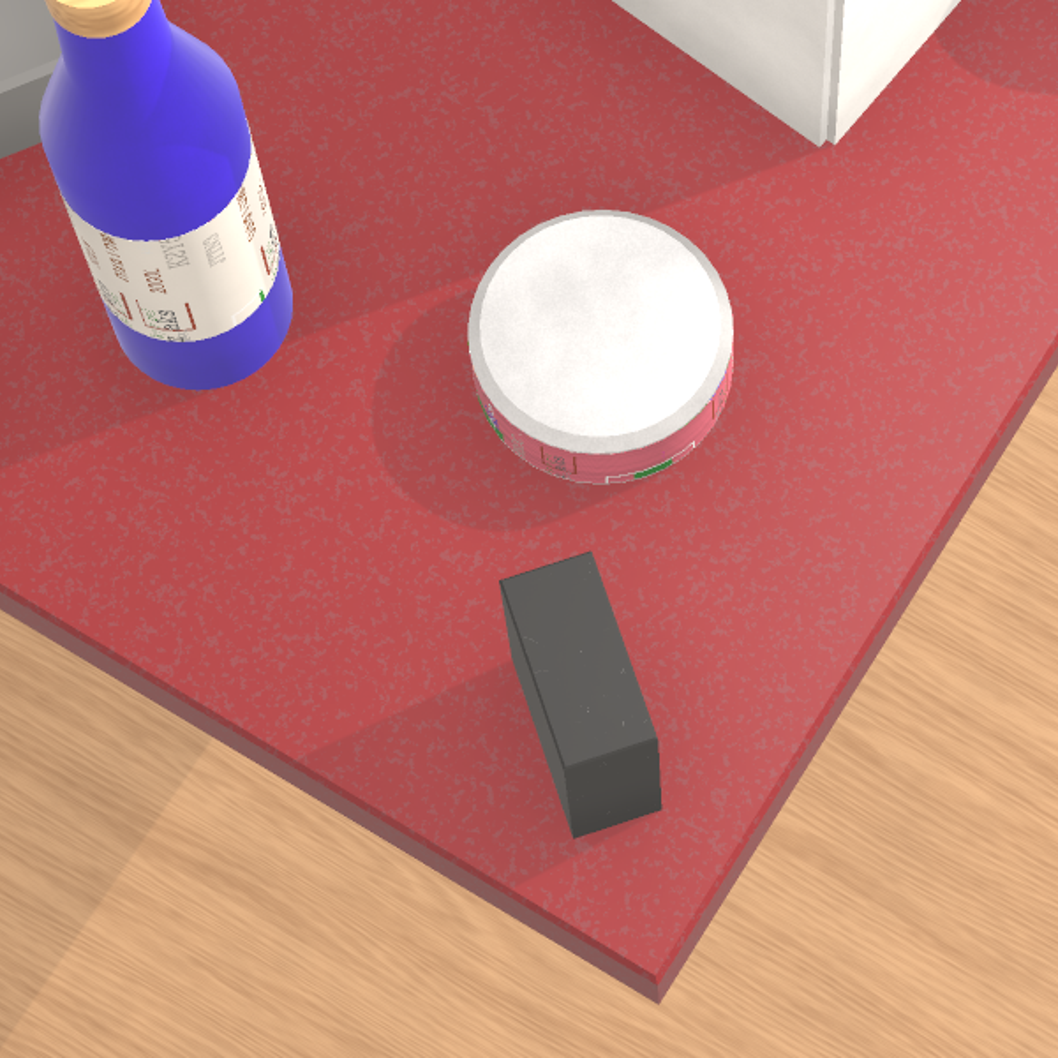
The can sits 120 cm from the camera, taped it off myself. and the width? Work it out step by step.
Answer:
Distance from the camera = 120.0 cm (given)
Edges: (469, 347), (732, 347)
Span in pixels = 732 - 469 = 263 px
Focal length ≈ 3630 px
Real span = distance from the camera · span in pixels / focal length = 120.0 · 263 / 3630 = 8.7 cm
